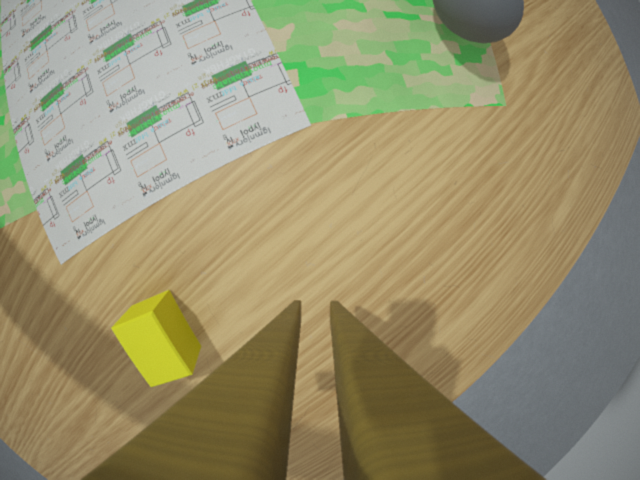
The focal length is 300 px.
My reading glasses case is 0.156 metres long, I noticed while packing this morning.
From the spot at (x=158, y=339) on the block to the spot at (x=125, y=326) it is 0.022 metres.
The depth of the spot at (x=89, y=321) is 0.175 metres.
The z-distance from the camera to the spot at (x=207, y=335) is 0.195 metres.
